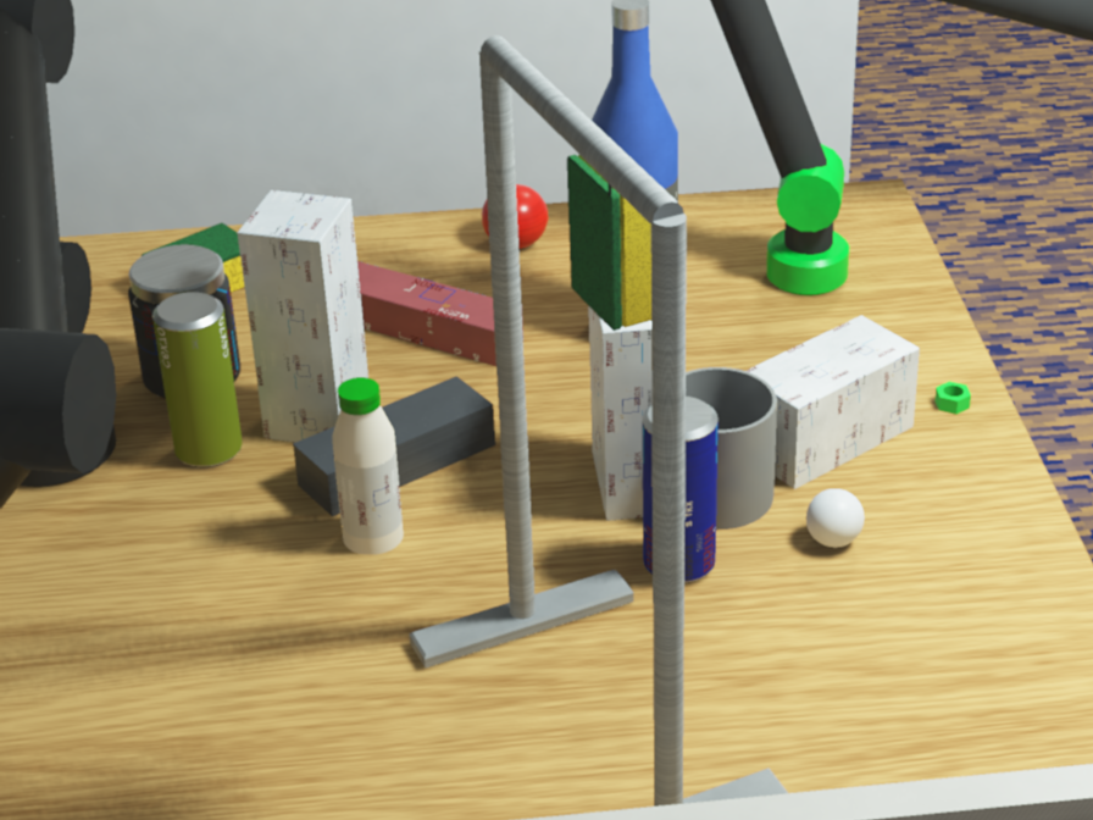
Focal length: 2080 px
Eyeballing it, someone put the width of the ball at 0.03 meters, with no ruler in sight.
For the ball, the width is 0.04 meters.
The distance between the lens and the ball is 1.52 meters.
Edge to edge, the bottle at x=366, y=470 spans 0.04 meters.
